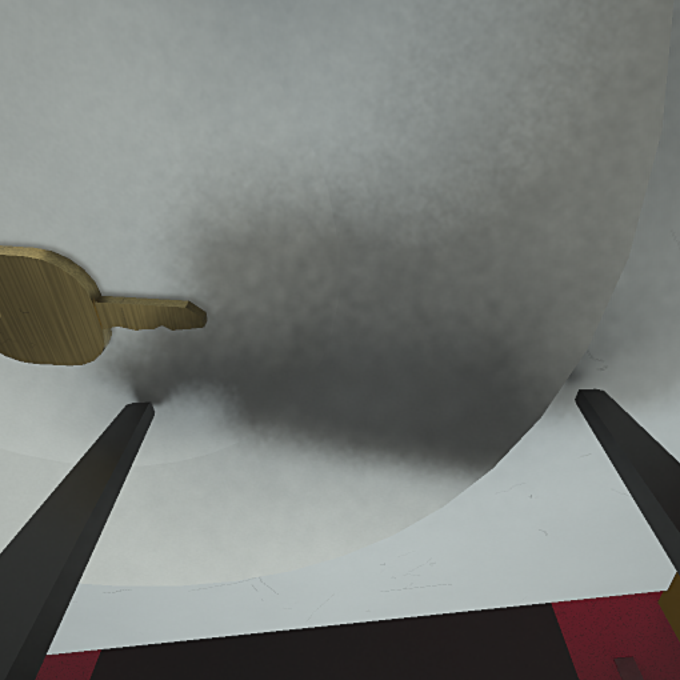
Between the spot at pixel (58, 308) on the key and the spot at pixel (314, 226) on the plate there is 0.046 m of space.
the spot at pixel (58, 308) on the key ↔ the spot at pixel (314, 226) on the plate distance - 0.046 m
